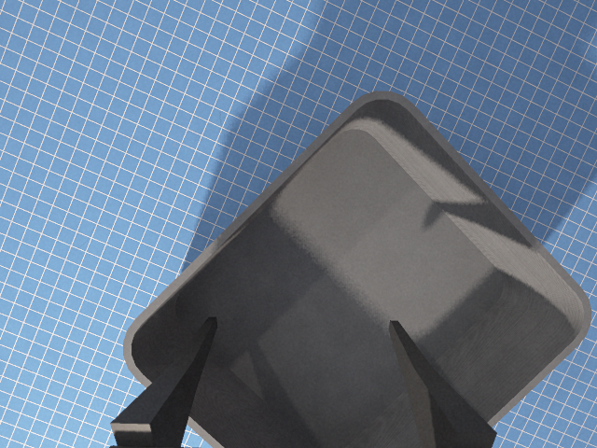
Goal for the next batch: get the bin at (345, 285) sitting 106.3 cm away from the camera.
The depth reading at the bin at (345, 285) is 17 cm.
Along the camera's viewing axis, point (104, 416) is 17.3 cm out.
